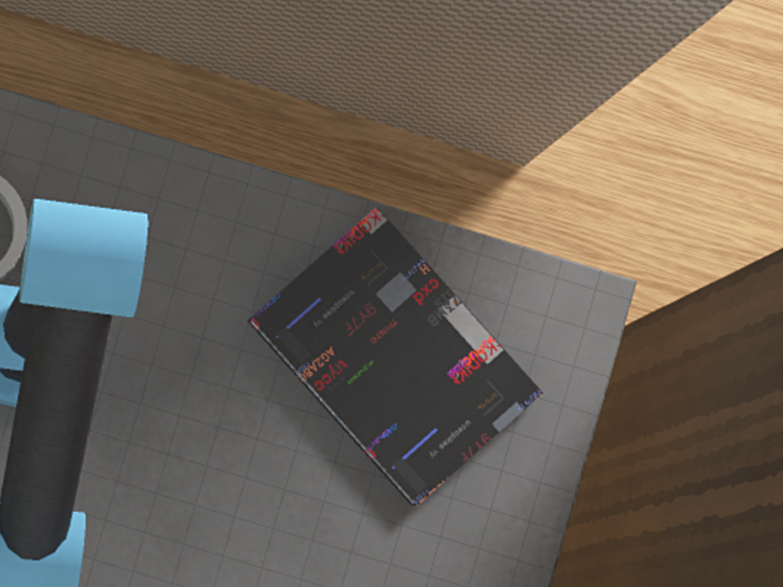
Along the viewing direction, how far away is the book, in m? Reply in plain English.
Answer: It's 2.45 m away.
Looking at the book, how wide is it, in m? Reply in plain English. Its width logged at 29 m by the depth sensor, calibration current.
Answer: About 0.13 m, going by the photo. Is 29 m a typo?
